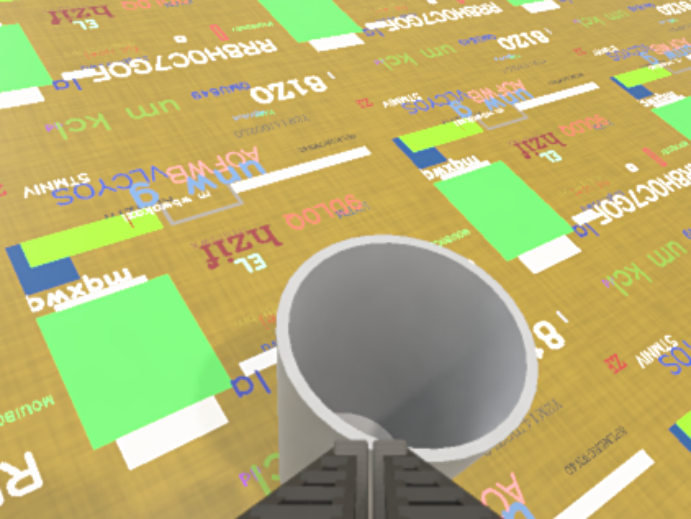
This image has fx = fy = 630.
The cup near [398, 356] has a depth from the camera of 21 cm.
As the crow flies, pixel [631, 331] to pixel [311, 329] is 18 cm.
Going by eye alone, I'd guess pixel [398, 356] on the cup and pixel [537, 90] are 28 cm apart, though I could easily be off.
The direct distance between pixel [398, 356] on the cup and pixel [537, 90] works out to 29 cm.
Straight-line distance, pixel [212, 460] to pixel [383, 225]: 14 cm.
